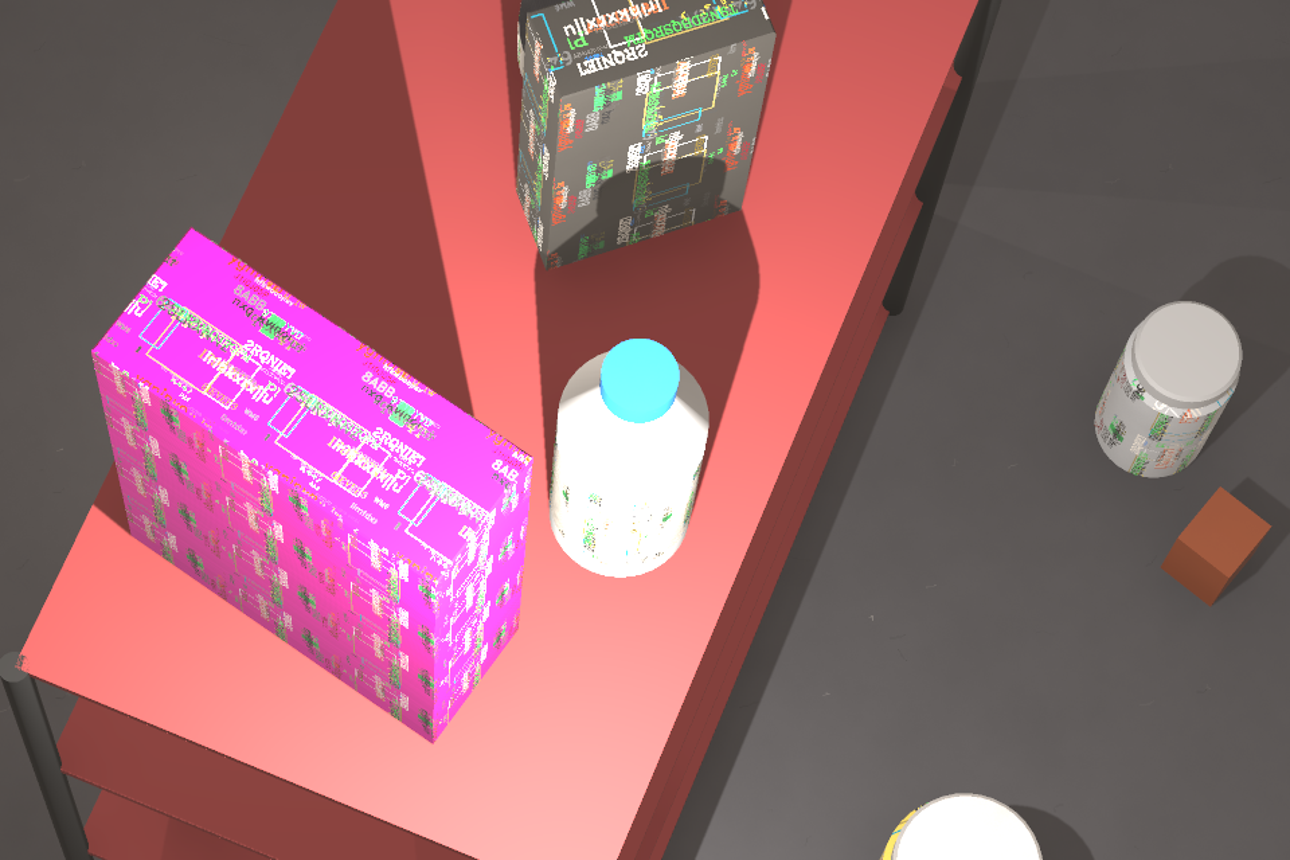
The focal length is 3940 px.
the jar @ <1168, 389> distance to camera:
2.06 meters
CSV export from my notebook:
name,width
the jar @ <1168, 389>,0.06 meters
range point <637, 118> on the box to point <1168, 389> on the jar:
0.57 meters
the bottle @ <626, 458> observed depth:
1.51 meters
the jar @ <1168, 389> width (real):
0.06 meters
